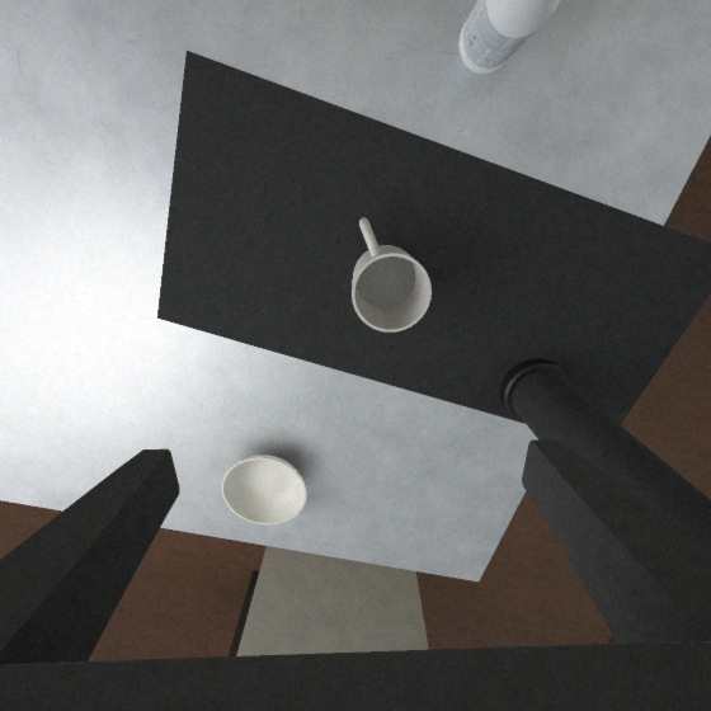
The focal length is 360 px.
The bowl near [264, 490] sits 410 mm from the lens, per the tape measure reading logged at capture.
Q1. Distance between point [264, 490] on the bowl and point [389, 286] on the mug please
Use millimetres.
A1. 269 mm

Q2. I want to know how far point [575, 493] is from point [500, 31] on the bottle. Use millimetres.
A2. 262 mm

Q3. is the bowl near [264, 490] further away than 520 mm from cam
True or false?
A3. False

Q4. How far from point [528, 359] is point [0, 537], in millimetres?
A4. 1606 mm

